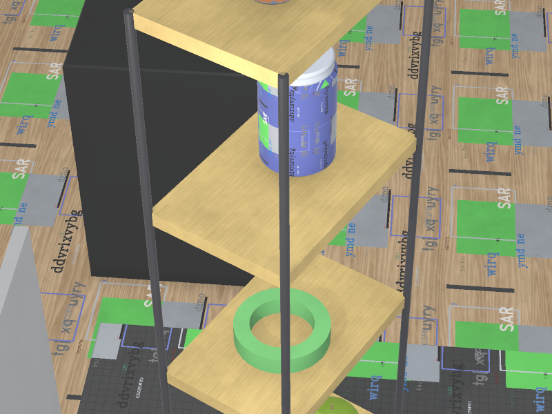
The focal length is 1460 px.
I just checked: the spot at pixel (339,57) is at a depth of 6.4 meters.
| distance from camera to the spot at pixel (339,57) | 6.4 meters. |
